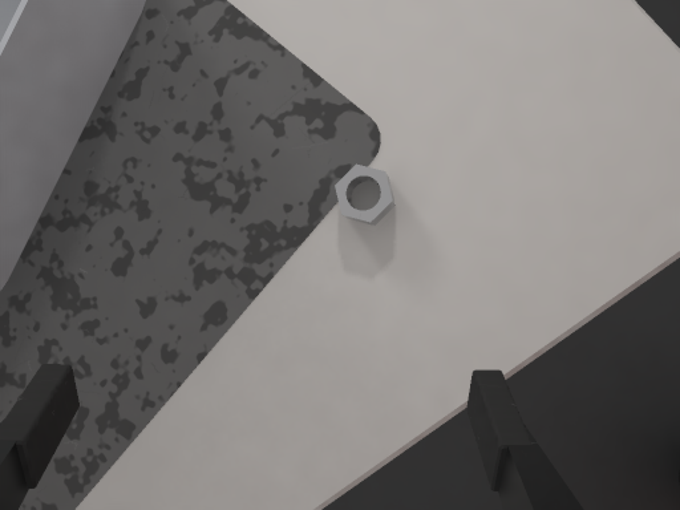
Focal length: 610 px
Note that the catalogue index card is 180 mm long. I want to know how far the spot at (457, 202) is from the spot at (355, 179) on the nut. 39 mm
